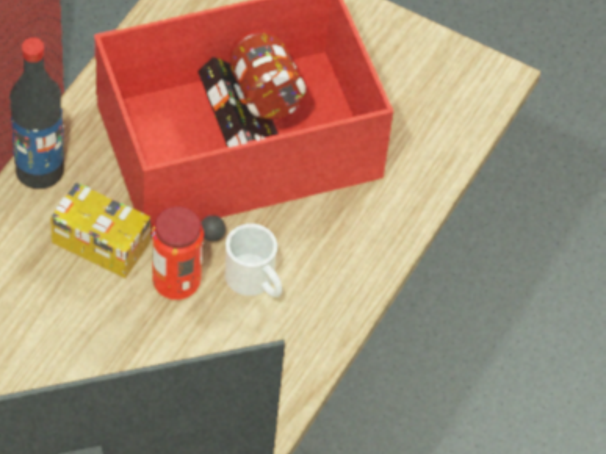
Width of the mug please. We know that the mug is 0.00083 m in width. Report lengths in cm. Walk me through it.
0.00083 m can't be right, so I'll go by the picture.
Depth ≈ 332.3 cm
Endpoints: (226, 260), (274, 260)
Apparent size = 274 - 226 = 48 px
Focal length ≈ 2310 px
Actual size = depth × apparent size / focal length = 332.3 × 48 / 2310 = 6.9 cm
